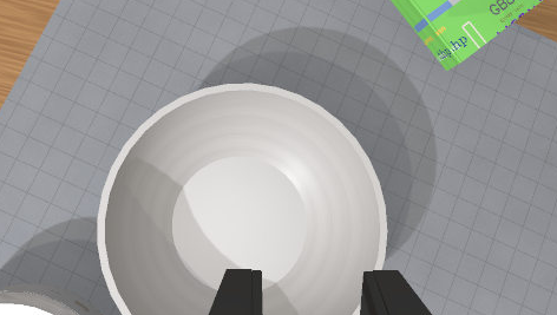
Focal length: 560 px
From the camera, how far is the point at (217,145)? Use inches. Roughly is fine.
10 inches
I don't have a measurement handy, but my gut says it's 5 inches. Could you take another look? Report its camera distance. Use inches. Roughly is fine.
10 inches
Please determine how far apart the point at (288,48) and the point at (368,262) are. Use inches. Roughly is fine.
4 inches
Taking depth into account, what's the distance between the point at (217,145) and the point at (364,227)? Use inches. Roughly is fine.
3 inches
